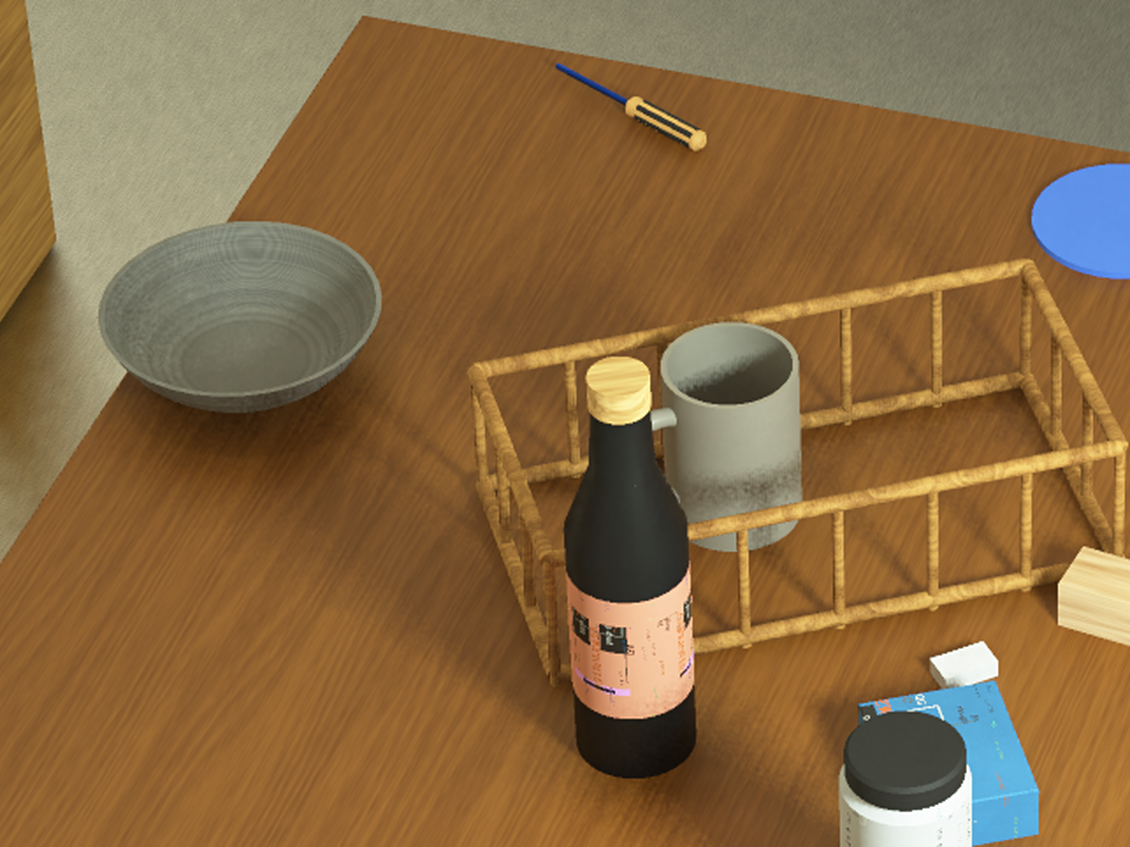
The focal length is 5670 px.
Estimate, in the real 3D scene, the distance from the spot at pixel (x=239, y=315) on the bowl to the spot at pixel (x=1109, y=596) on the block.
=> 53 cm
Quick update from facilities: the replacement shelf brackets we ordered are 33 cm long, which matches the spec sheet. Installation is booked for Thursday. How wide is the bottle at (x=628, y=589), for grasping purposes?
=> 6 cm
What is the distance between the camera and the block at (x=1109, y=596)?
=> 285 cm
